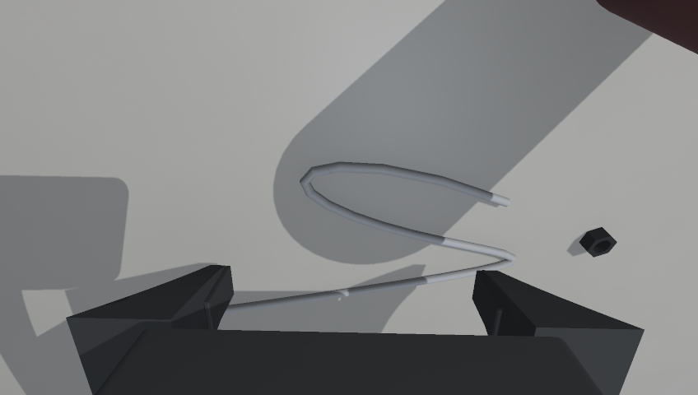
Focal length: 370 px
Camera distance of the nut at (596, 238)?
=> 178 mm
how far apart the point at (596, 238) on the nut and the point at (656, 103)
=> 67 mm
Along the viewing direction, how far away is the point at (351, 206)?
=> 155 mm
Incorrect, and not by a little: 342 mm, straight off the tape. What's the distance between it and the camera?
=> 342 mm
